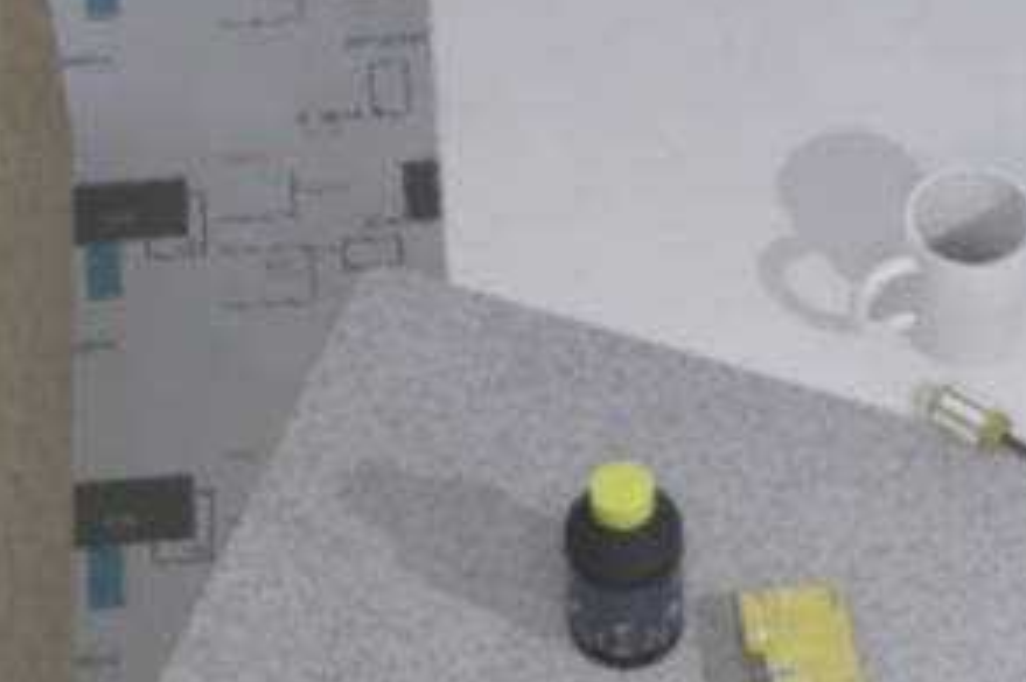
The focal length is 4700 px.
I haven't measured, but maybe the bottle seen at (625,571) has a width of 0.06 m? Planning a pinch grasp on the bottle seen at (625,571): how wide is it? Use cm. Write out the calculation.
Distance ≈ 230.8 cm
Edge pixels: (564, 569), (680, 563)
Size in pixels = sqrt((680 - 564)^2 + (569 - 563)^2) = 116 px
Actual size = distance * size in pixels / focal length = 230.8 * 116 / 4700 = 5.7 cm
